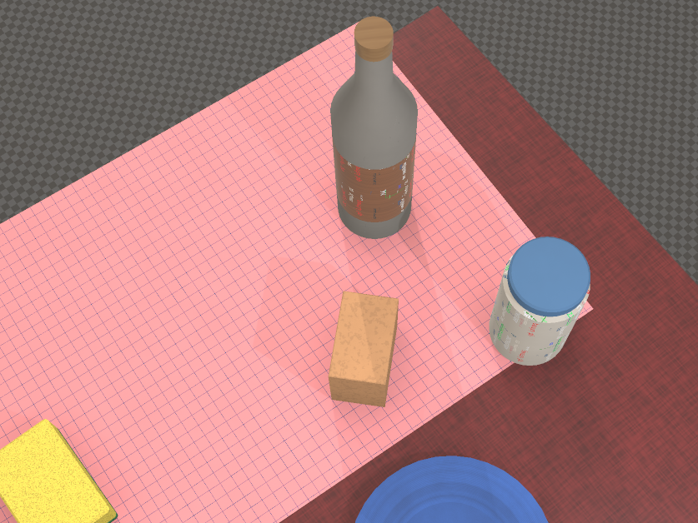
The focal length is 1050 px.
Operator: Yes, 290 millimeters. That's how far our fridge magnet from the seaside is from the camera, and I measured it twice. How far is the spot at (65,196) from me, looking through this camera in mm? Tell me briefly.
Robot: Estimated at 1103 millimeters.
